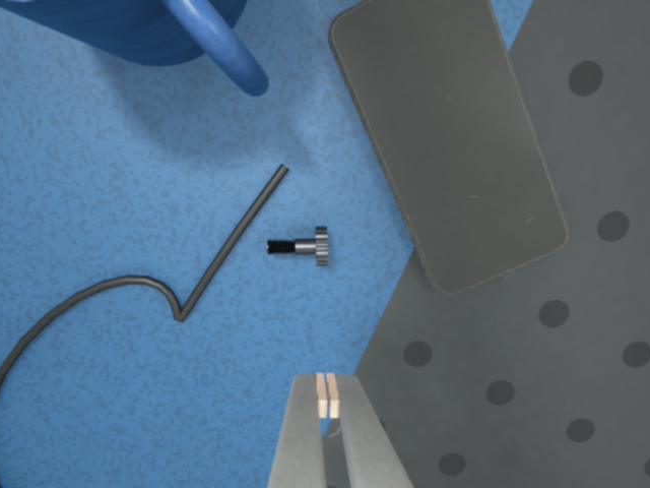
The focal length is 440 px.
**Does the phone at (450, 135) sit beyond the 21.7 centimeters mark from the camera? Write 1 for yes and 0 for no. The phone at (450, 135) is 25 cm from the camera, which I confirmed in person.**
1.

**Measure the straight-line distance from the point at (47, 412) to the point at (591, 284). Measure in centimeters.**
37.1

